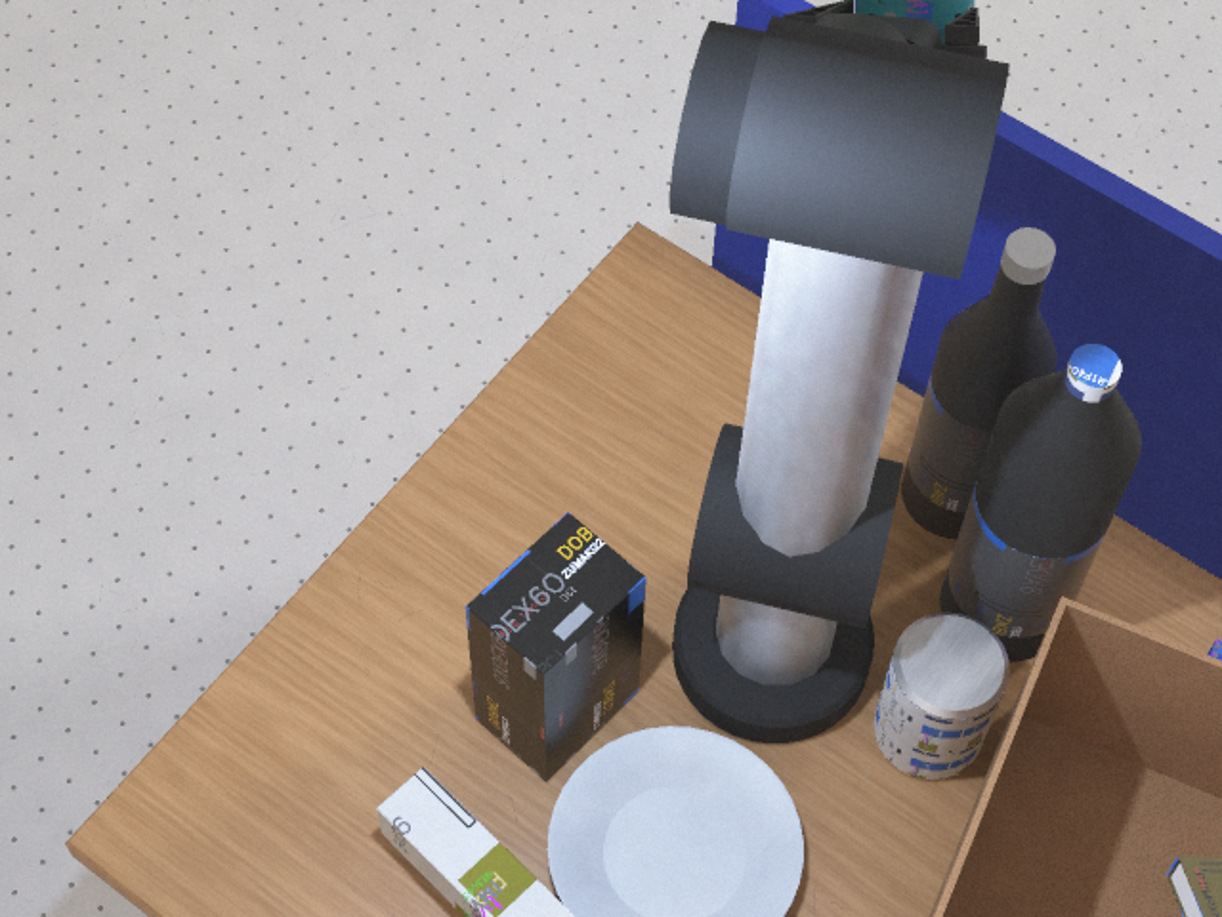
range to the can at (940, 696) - 1.37 meters.
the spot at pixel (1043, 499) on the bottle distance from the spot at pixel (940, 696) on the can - 0.15 meters.
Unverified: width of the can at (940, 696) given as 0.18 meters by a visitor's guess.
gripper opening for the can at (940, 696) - 0.07 meters.
